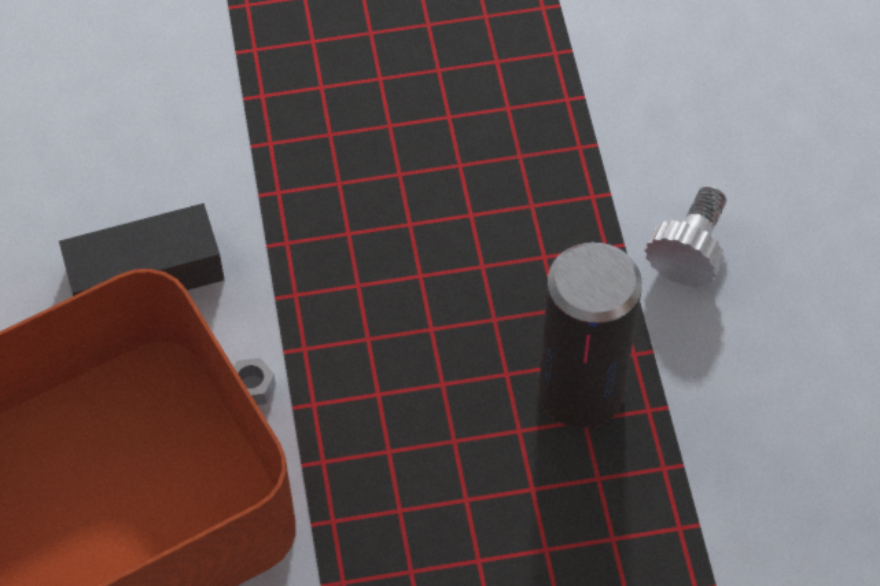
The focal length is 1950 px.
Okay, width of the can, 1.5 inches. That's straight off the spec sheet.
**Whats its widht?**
1.5 inches

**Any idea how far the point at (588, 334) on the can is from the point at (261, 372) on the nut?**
6.8 inches

